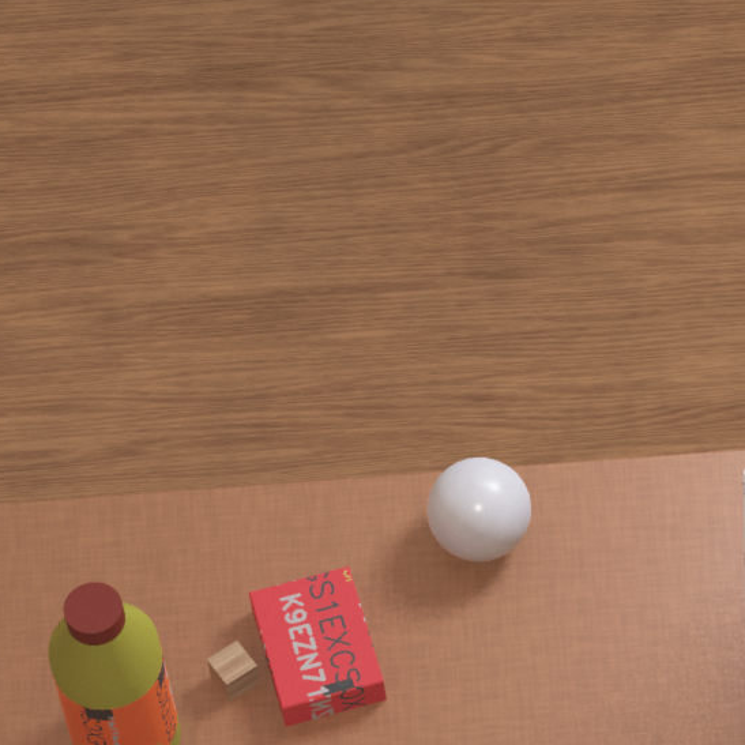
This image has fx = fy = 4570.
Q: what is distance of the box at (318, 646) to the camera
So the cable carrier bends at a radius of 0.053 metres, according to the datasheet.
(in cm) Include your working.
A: Actual size: about 7.8 cm
Endpoints: (299, 579), (337, 713)
Size in pixels = sqrt((337 - 299)^2 + (713 - 579)^2) = 139 px
Depth = focal length * actual size / size in pixels = 4570 * 7.8 / 139 = 256.4 cm
